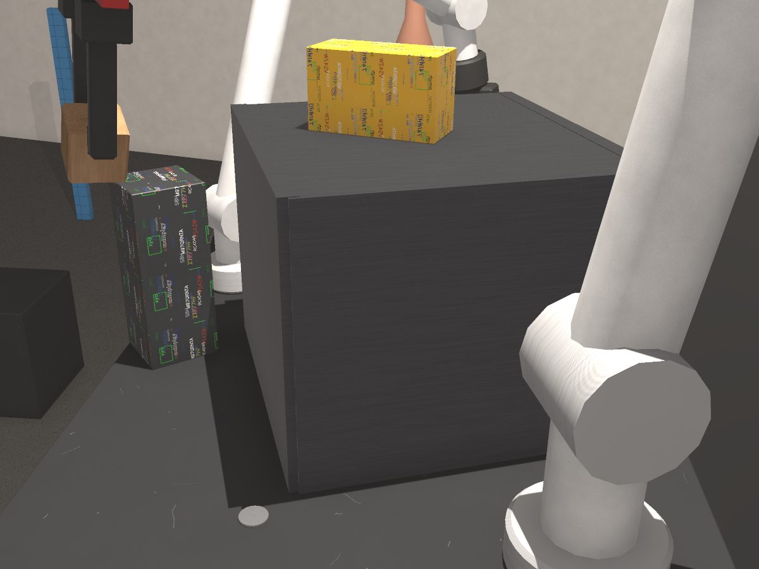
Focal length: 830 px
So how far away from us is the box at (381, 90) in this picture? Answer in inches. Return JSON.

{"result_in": 28.4}

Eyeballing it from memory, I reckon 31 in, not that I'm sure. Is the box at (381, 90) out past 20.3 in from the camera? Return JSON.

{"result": true}

